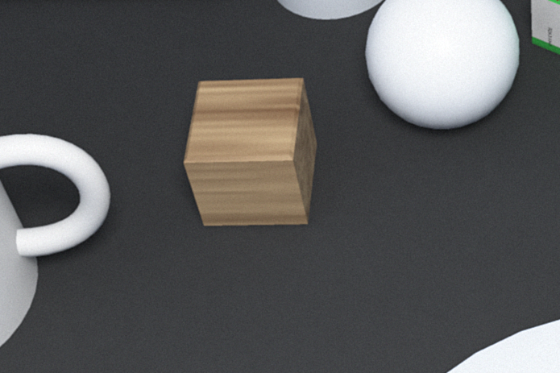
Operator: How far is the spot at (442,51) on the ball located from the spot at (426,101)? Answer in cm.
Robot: 1.9 centimeters
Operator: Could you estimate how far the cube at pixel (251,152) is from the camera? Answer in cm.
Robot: 47.4 centimeters
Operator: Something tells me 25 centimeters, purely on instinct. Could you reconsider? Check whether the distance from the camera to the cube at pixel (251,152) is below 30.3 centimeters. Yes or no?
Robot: no
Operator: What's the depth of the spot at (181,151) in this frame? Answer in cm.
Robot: 53.1 centimeters
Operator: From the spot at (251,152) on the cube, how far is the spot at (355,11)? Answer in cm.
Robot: 11.2 centimeters
